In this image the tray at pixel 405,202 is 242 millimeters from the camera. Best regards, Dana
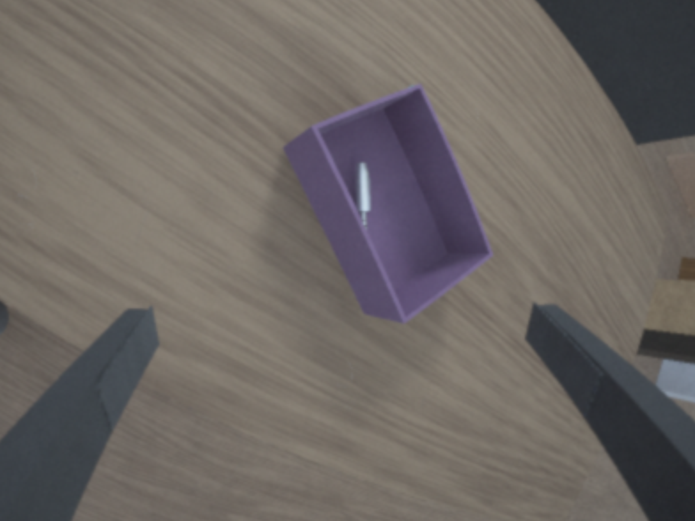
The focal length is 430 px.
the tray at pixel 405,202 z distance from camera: 242 millimeters
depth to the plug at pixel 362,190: 220 millimeters
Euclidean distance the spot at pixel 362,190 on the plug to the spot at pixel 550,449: 287 millimeters
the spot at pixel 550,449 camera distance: 324 millimeters
